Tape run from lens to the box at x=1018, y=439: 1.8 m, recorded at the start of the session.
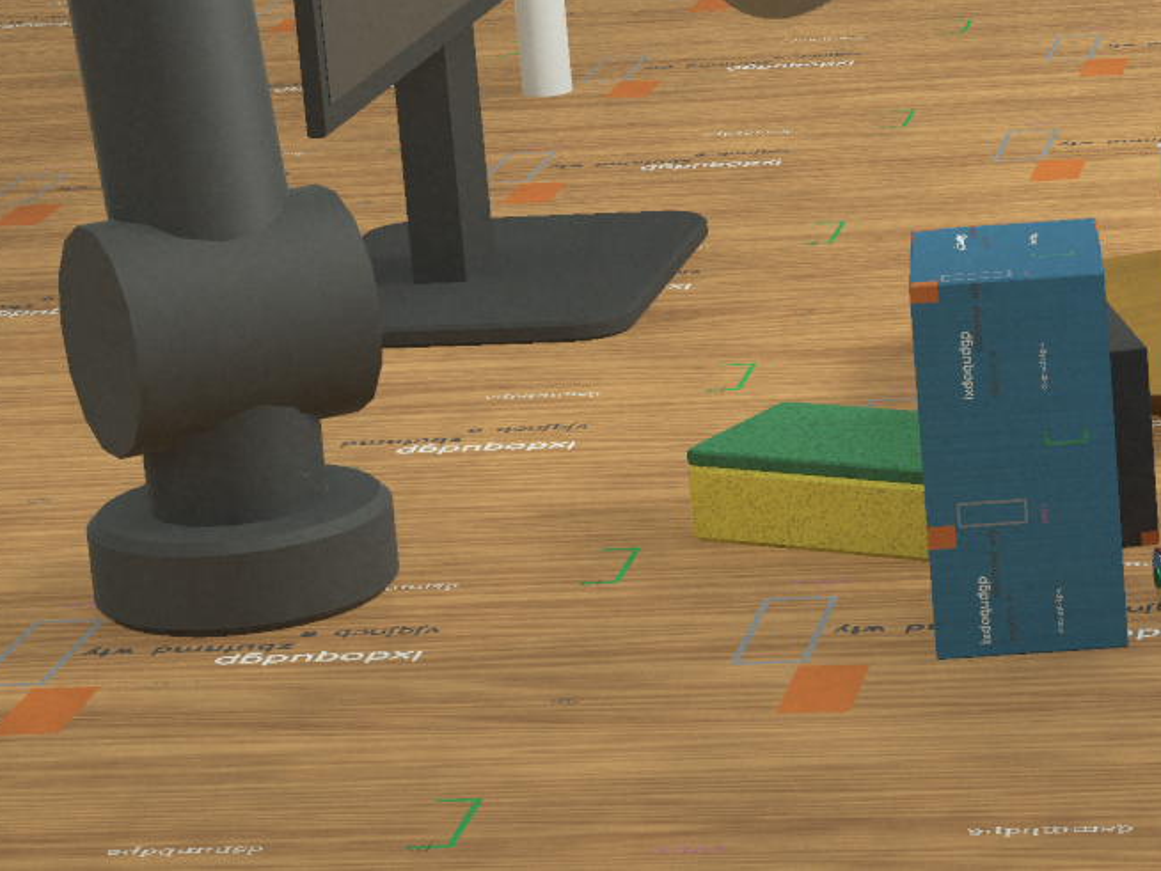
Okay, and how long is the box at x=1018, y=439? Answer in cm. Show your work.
Distance from the camera: about 180.0 cm (from the question)
Endpoints: (1002, 224), (1031, 654)
Apparent span = sqrt((1031 - 1002)^2 + (654 - 224)^2) = 431 px
Focal length: about 4600 px
Actual span = distance from the camera * apparent span / focal length = 180.0 * 431 / 4600 = 16.9 cm
